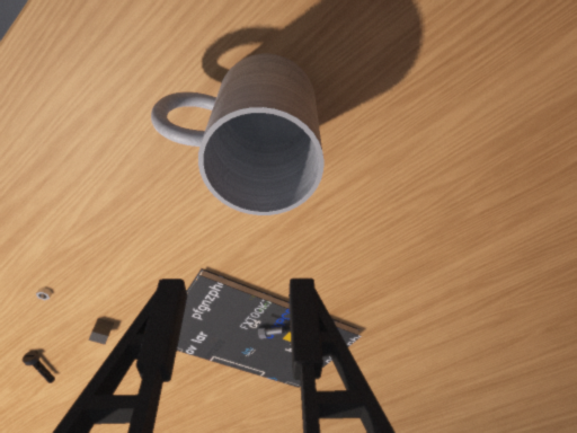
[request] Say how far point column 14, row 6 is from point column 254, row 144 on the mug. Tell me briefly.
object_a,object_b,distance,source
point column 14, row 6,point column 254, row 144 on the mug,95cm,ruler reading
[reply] 95cm, going by the figure you gave.
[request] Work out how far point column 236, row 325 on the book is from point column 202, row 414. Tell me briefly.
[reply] Straight line: 21.2cm.
